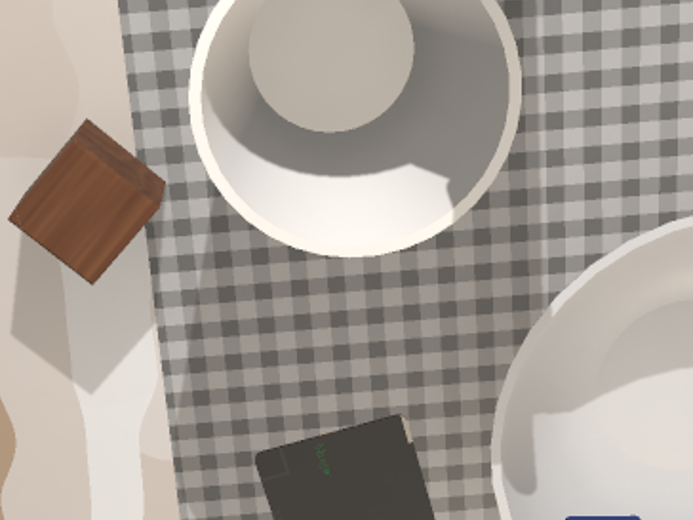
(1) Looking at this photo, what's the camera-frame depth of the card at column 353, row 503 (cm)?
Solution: 42cm
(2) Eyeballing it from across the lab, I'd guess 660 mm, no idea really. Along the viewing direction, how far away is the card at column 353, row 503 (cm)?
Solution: 42cm
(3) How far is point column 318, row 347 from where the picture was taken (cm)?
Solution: 40.1cm
